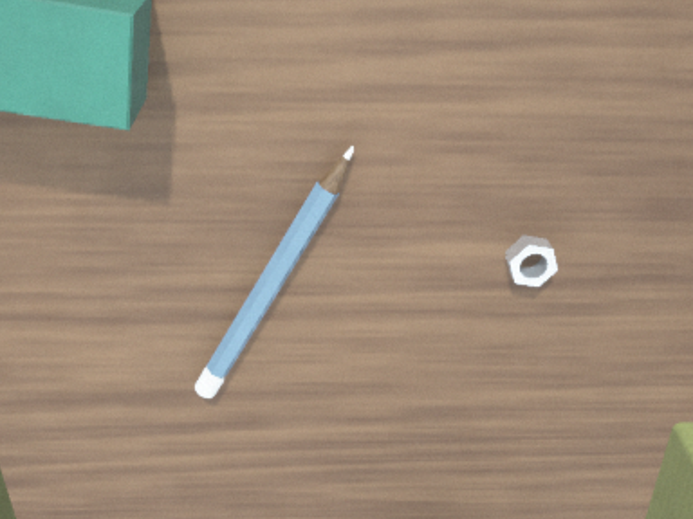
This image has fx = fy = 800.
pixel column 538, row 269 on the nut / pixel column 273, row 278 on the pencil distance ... 119 millimetres.
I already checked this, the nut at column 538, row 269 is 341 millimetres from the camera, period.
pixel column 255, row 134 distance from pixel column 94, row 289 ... 99 millimetres.
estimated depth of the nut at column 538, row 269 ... 341 millimetres.
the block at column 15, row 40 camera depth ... 252 millimetres.
